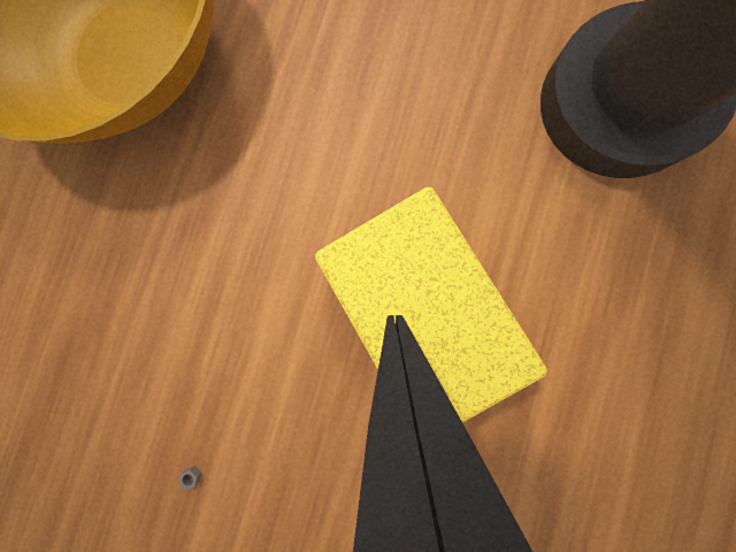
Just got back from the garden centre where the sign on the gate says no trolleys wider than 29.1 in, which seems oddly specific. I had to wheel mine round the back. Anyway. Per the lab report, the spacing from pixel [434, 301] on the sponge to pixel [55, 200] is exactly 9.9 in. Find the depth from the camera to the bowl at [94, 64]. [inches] The camera is 8 in from the bowl at [94, 64].
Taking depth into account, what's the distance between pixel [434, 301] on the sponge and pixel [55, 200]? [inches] That's given as 9.9 in.
